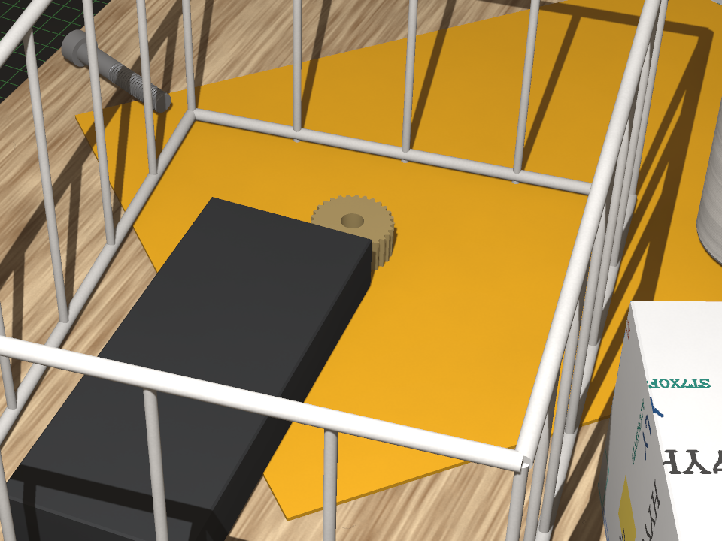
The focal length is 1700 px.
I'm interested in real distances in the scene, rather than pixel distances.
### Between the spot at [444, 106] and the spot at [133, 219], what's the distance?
around 0.163 m

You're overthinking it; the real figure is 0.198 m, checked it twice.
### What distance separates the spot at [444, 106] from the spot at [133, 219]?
0.198 m

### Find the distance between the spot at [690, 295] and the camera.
around 0.846 m

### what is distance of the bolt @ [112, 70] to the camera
around 0.956 m

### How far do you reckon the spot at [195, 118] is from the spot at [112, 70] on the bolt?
around 0.059 m

